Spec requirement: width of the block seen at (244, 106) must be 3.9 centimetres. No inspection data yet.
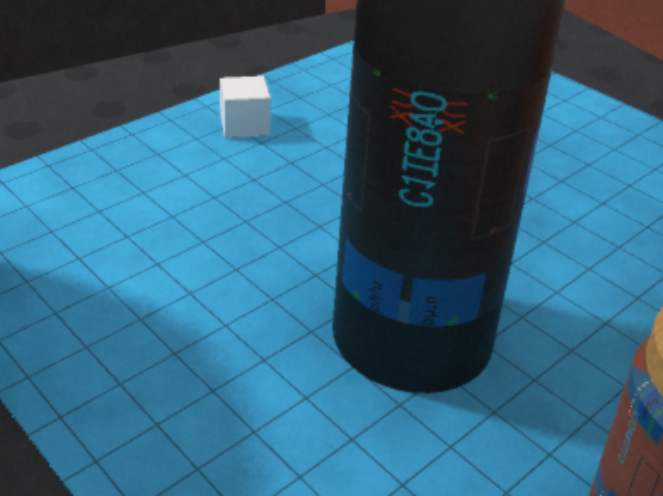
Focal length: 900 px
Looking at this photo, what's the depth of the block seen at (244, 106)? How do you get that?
True span ≈ 3.0 cm
Edges: (220, 107), (270, 107)
Apparent span = 270 - 220 = 50 px
Depth = focal length · true span / apparent span = 900 · 3.0 / 50 = 54.0 cm
